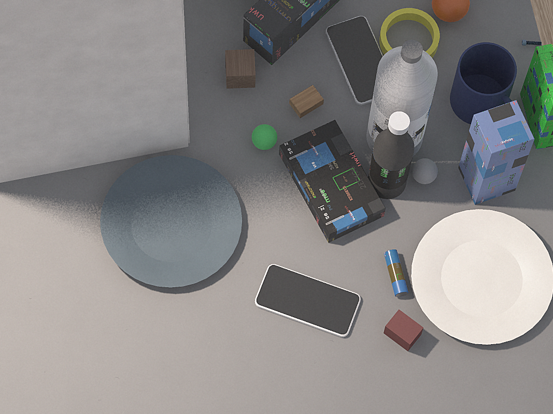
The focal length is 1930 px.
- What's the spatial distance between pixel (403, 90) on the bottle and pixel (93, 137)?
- around 0.48 meters
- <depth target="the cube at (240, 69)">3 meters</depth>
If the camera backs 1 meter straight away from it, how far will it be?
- 4 meters
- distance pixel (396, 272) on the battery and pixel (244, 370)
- around 0.27 meters
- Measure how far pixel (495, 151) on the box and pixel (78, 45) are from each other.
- around 0.63 meters
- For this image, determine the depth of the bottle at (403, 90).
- around 2.77 meters
